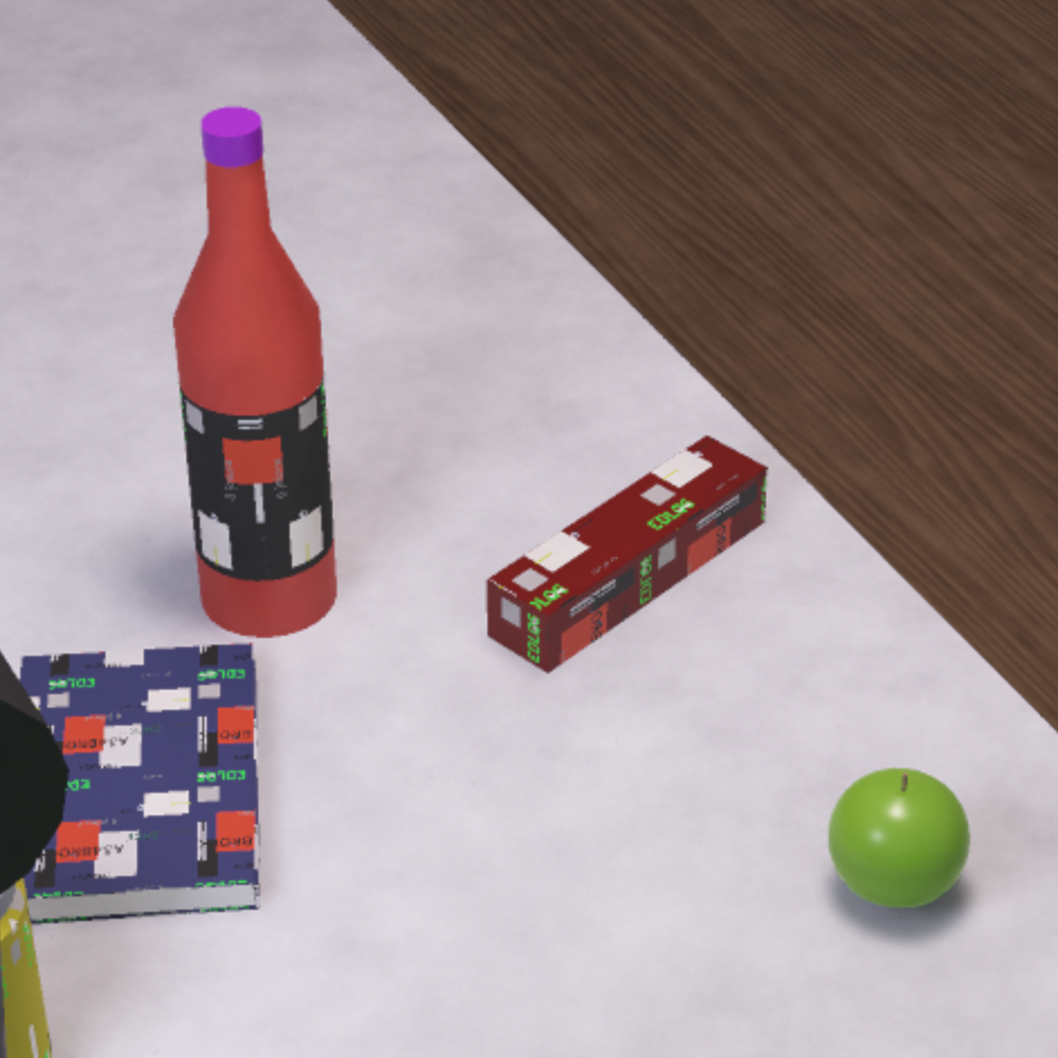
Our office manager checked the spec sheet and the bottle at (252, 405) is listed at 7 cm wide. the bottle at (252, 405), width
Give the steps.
True size = 7.0 cm, as given
No estimate is needed, so the answer is 7.0 cm.
